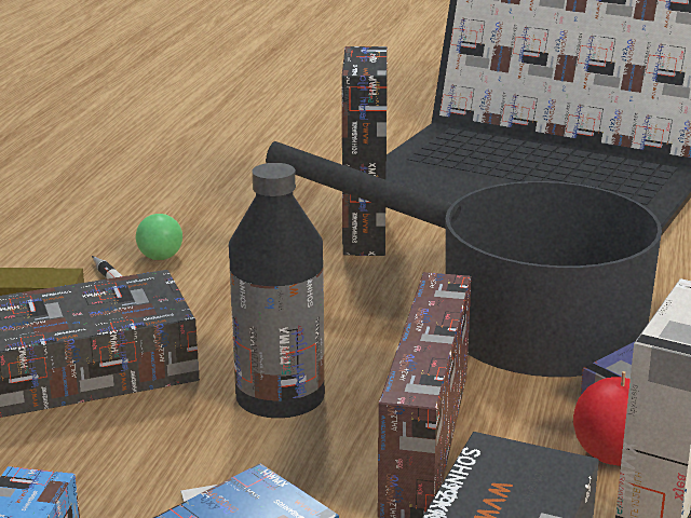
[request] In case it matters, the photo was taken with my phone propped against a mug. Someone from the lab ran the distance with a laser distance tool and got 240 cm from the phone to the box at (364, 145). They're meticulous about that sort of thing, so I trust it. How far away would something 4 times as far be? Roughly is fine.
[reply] 960 cm
